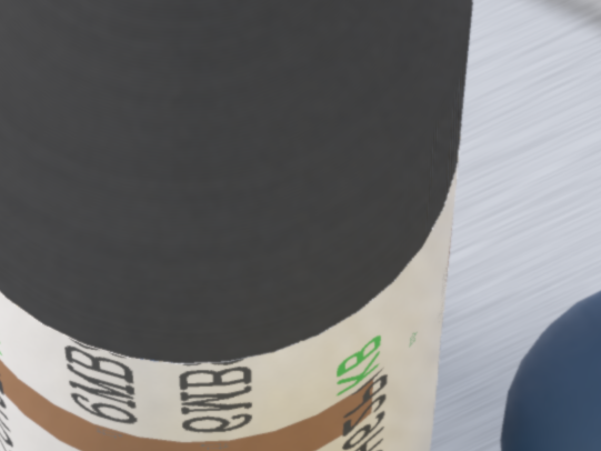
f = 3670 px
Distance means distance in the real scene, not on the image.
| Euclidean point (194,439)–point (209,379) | 22 mm. |
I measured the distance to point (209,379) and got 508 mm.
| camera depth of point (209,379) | 508 mm. |
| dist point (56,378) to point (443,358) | 157 mm. |
